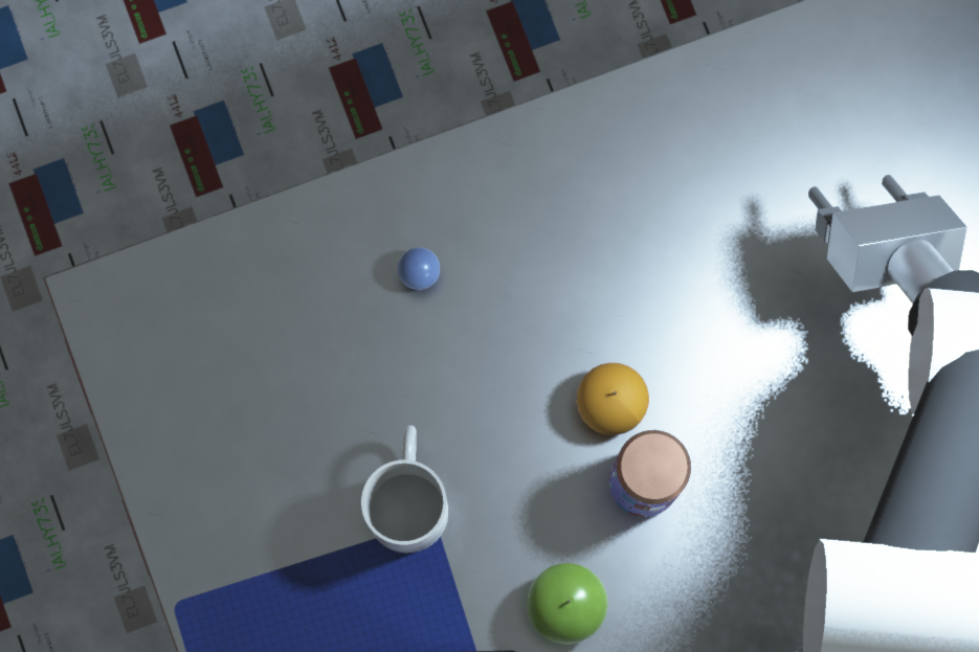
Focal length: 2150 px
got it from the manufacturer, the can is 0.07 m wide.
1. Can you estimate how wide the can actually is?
0.07 m.
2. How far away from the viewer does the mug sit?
2.14 m.
